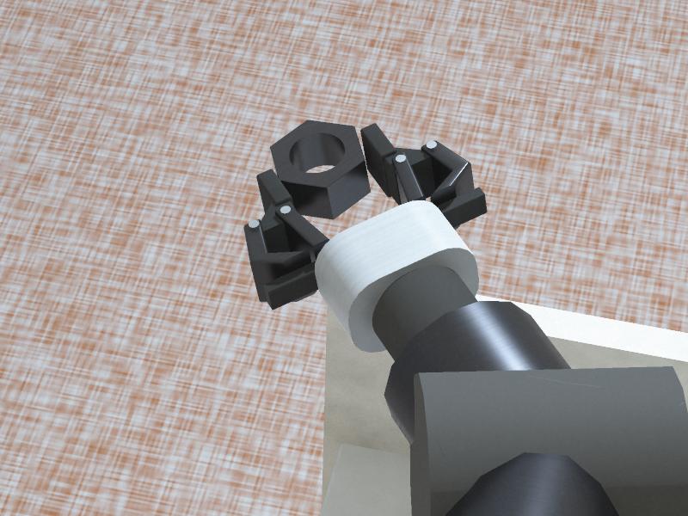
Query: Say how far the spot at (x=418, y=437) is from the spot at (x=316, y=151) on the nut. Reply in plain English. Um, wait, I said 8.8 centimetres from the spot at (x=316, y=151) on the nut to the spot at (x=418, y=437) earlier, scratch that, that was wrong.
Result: As the crow flies, the spot at (x=316, y=151) on the nut to the spot at (x=418, y=437) is 18.8 centimetres.
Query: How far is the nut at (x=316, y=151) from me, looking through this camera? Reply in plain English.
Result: The range from the camera to the nut at (x=316, y=151) is 103.6 centimetres.
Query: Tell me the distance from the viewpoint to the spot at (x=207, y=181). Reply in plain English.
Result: The distance from the camera to the spot at (x=207, y=181) is 236.5 centimetres.
